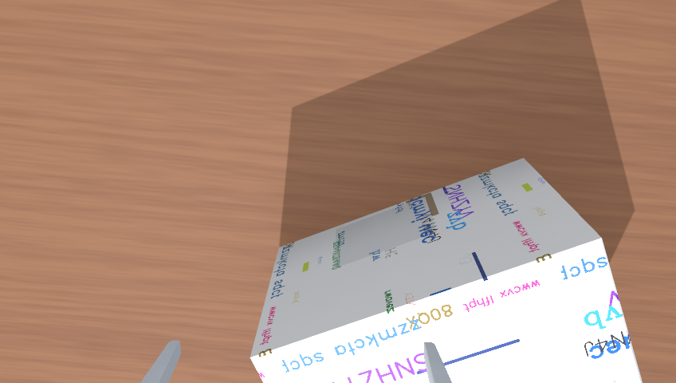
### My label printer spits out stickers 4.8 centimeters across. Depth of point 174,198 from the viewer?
Around 30.7 centimeters

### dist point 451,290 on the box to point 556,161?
Around 12 centimeters

